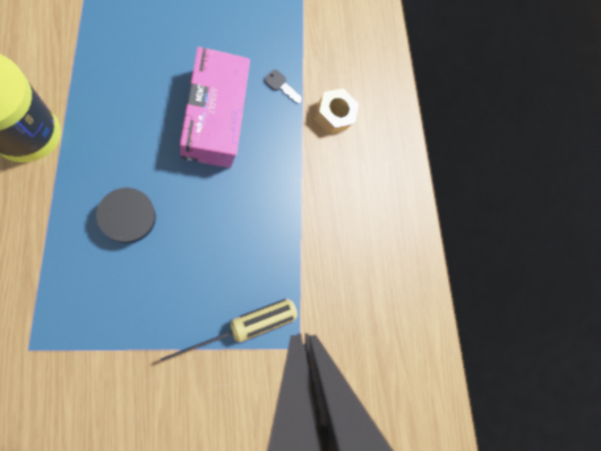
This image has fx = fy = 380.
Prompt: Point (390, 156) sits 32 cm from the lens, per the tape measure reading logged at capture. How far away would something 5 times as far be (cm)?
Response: That would be 160 cm.

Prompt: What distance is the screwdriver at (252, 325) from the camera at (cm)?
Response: It's 24.9 cm away.

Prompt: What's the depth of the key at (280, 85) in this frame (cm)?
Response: The depth is 29.7 cm.

